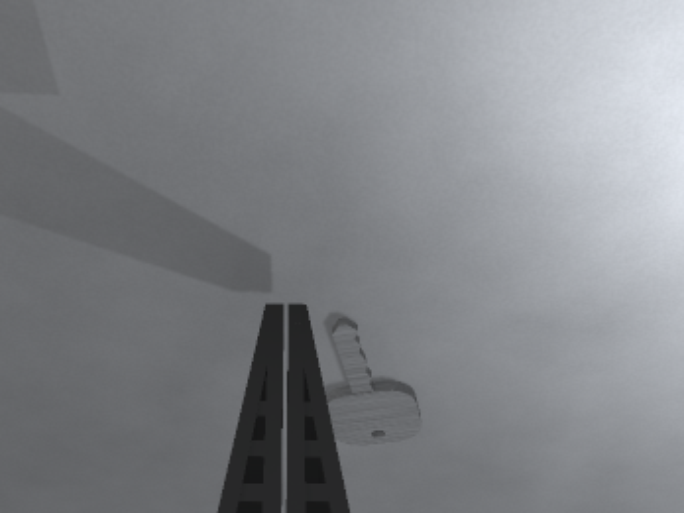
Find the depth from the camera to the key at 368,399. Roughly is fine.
Roughly 18 cm.
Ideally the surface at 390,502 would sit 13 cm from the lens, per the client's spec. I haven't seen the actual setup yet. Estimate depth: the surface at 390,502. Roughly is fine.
Roughly 23 cm.
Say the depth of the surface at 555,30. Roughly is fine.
Roughly 12 cm.
